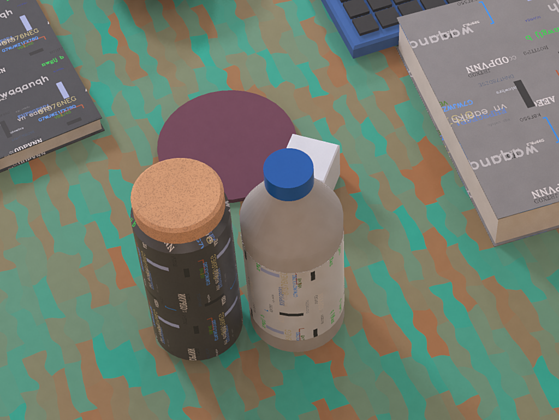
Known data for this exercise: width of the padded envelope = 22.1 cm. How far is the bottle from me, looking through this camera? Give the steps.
Physical span ~ 6.3 cm
Edges: (242, 251), (343, 248)
Span in pixels = sqrt((343 - 242)**2 + (251 - 248)**2) = 101 px
Focal length ~ 1470 px
Depth = focal length * physical span / span in pixels = 1470 * 6.3 / 101 = 91.7 cm
